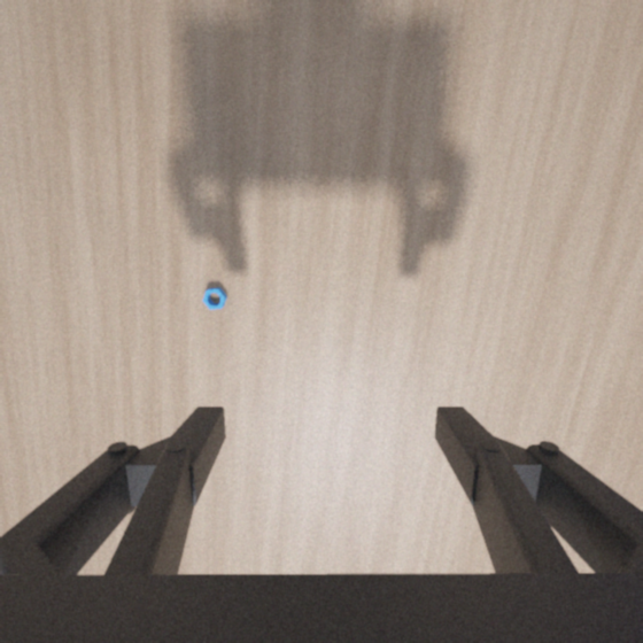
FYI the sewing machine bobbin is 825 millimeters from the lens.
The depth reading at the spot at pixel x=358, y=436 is 206 millimeters.
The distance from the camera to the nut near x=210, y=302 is 186 millimeters.
